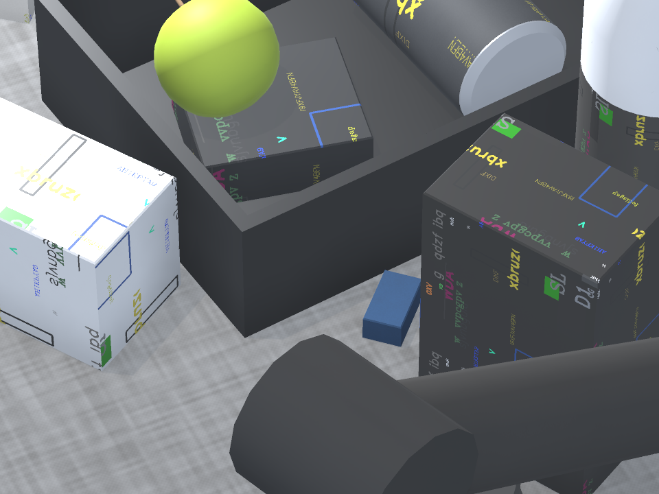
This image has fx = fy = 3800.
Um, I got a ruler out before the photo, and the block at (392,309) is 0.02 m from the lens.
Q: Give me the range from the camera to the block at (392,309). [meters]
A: It looks closer to 1.86 m, so I'd double-check that 0.02 m.
